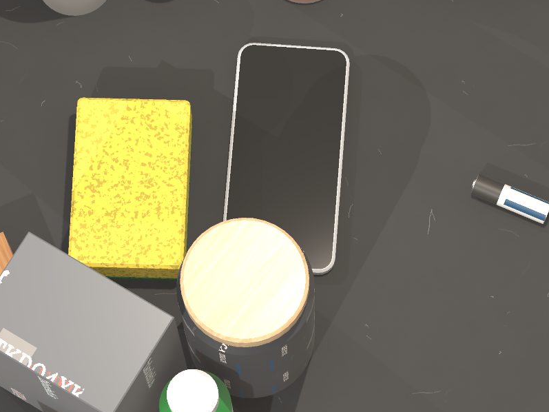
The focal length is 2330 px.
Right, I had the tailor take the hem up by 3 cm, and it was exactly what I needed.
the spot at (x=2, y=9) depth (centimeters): 153
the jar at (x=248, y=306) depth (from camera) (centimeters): 132
